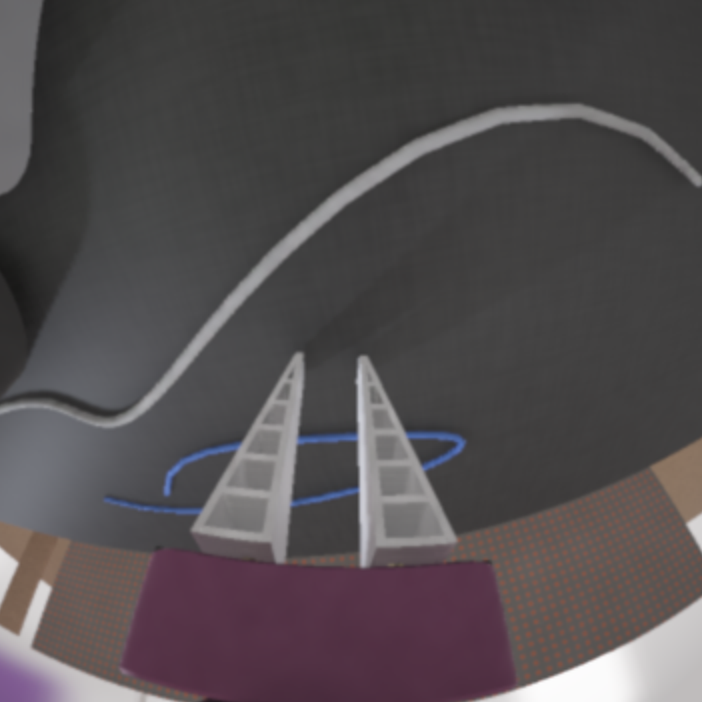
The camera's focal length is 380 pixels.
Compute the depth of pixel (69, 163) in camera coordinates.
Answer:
109 mm or so.
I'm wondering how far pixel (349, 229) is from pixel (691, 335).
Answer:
Around 242 mm.
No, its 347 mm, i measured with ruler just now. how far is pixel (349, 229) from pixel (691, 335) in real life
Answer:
Using the given value, 347 mm.
